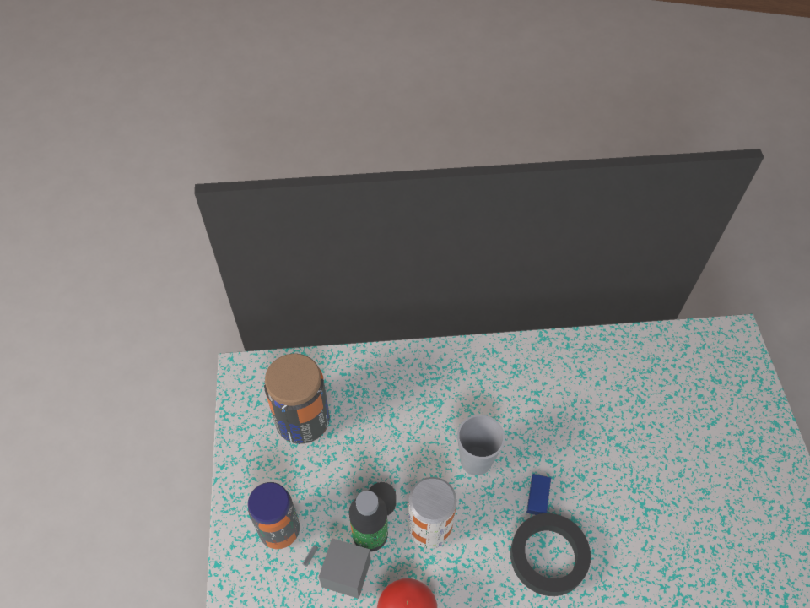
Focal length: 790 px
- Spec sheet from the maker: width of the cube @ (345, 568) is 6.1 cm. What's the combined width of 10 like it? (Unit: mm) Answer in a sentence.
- Going by the figure you gave, it's 610 millimetres.
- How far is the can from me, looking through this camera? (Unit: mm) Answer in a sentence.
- The scene depth at the can is 1067 millimetres.
